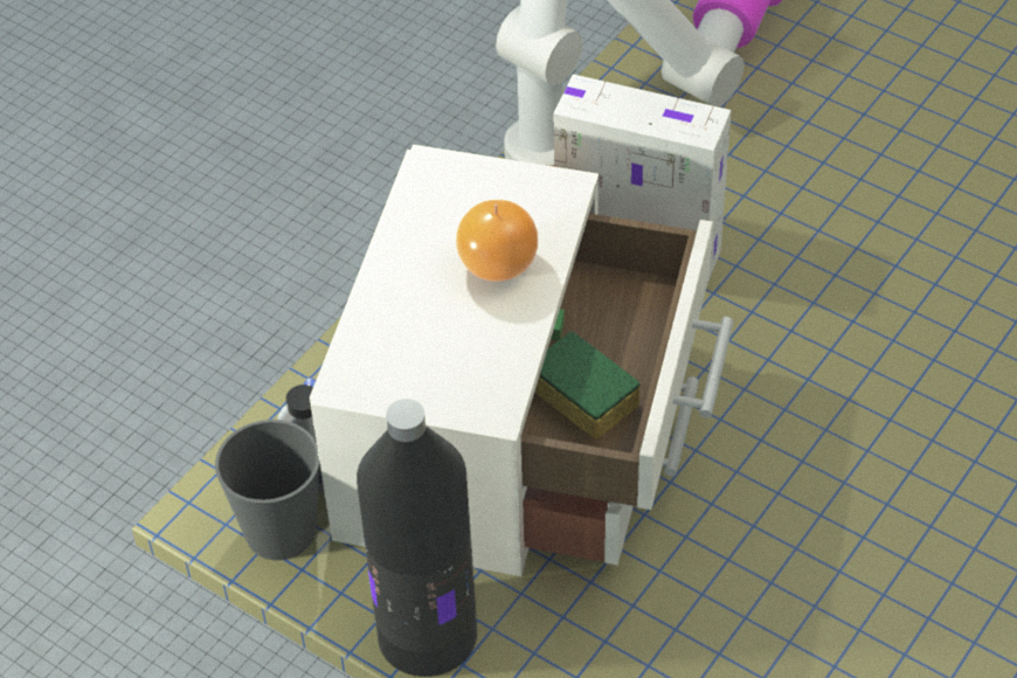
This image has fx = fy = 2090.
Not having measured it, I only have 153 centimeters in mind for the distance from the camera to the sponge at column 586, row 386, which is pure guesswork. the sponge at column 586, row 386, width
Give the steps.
Depth: about 184.5 cm
Edge pixels: (546, 355), (625, 416)
Span in pixels = sqrt((625 - 546)^2 + (416 - 355)^2) = 100 px
Real span = depth * span in pixels / focal length = 184.5 * 100 / 2090 = 8.8 cm
